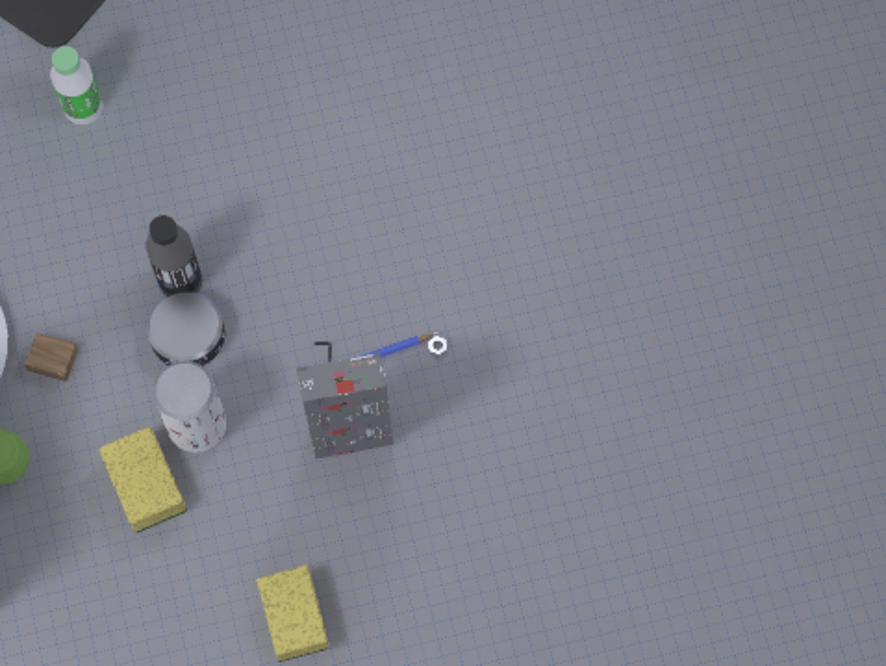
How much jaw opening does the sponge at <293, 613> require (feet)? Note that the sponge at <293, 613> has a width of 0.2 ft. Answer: 0.2
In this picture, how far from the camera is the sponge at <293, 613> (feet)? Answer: 8.3
